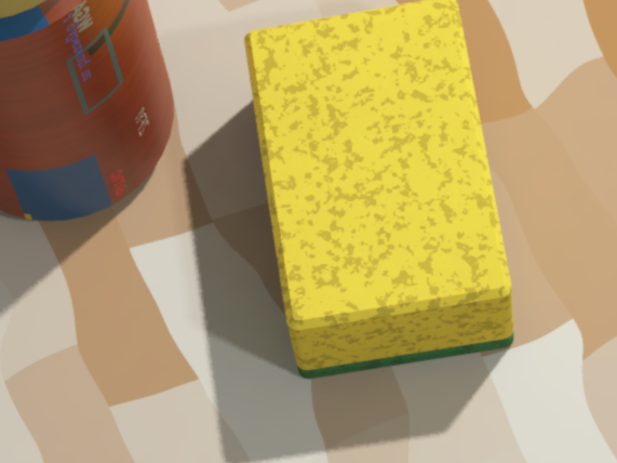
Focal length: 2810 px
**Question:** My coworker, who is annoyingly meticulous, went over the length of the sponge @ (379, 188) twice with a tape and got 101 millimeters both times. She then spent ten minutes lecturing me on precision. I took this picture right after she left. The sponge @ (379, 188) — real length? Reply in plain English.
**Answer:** It's 101 millimeters.

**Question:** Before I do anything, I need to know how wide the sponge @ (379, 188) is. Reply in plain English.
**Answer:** 61 millimeters

